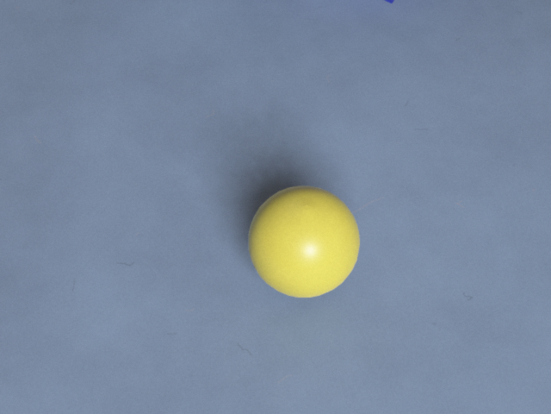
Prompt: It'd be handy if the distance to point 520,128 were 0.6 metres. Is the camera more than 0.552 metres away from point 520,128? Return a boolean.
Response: false

